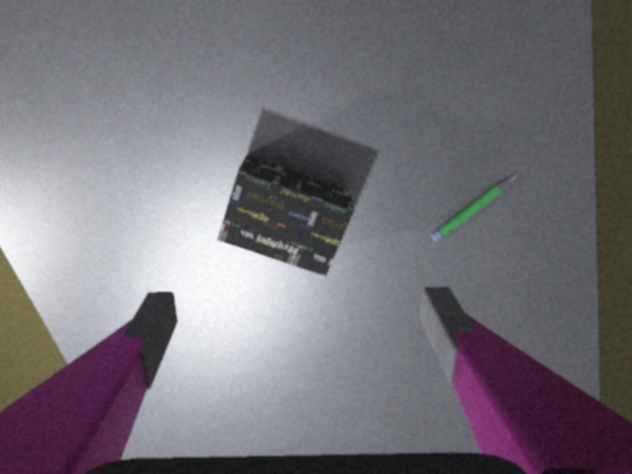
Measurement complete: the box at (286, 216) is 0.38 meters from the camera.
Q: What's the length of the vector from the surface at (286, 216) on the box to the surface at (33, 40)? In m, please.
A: 0.251
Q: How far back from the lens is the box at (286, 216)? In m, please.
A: 0.38
